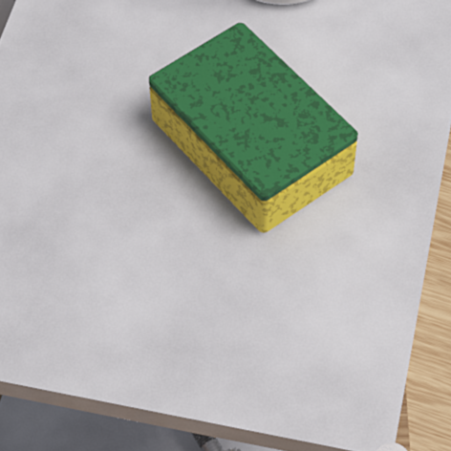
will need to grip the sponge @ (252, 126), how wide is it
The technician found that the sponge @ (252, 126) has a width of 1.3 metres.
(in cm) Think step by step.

1.3 metres can't be right, so I'll go by the picture.
Depth ≈ 65.4 cm
Endpoints: (202, 171), (300, 77)
Size in pixels = √((300 − 202)² + (171 − 77)²) = 136 px
Focal length ≈ 1340 px
Physical size = depth × size in pixels ÷ focal length = 65.4 × 136 ÷ 1340 = 6.6 cm
